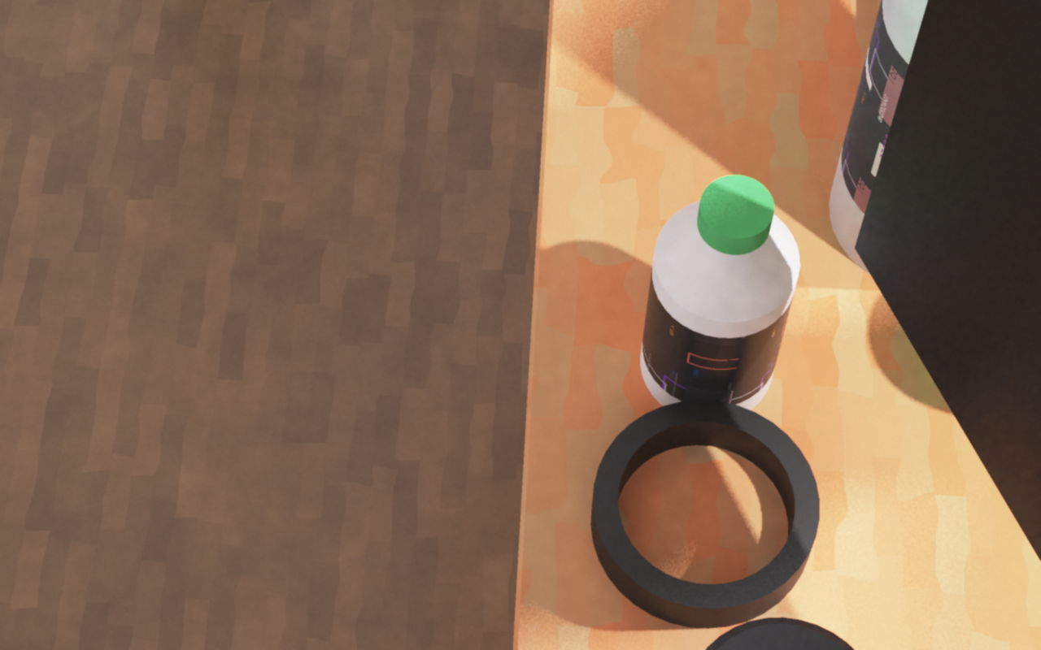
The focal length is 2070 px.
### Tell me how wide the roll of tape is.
0.096 m

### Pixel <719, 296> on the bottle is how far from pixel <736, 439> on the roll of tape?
0.093 m

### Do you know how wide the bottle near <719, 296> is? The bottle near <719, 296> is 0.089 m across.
0.089 m

